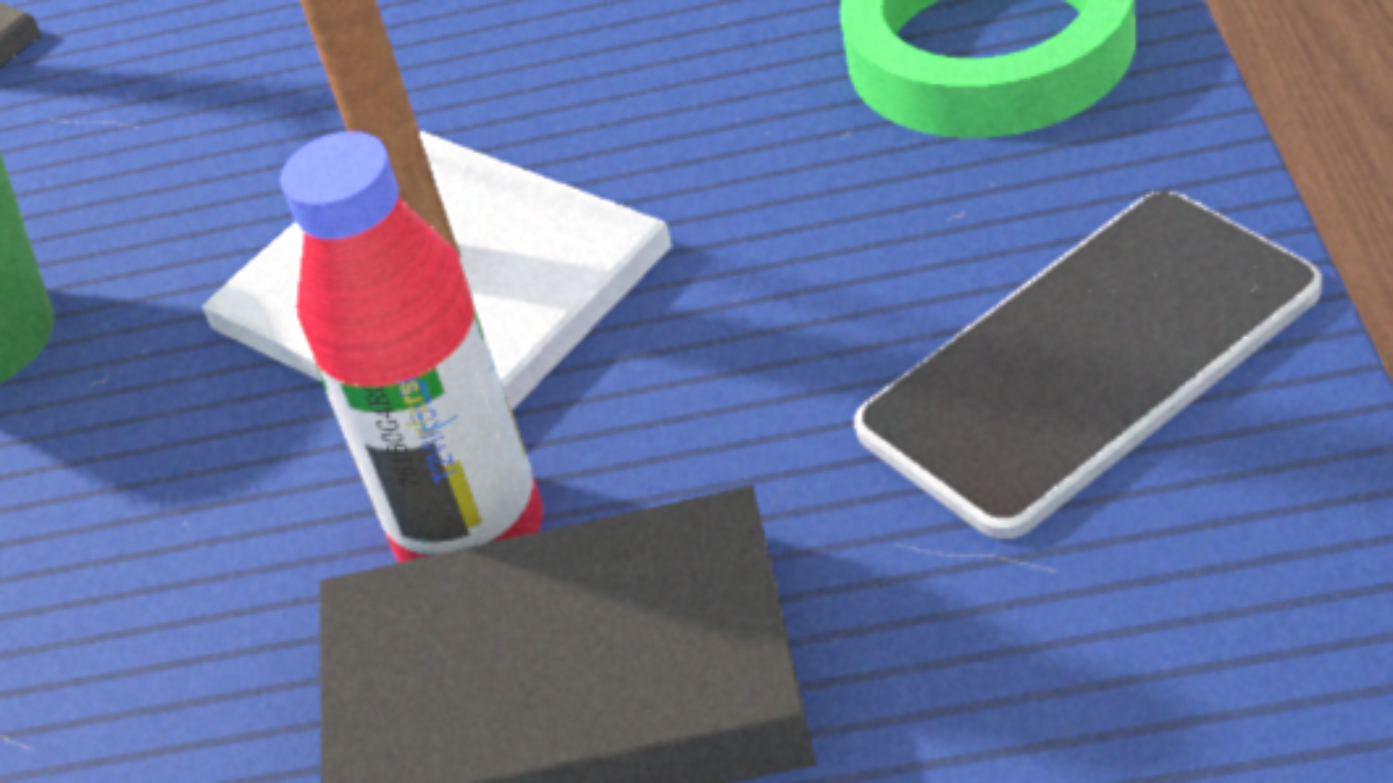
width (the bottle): 1.9 inches
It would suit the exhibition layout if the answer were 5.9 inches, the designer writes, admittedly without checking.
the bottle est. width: 1.9 inches
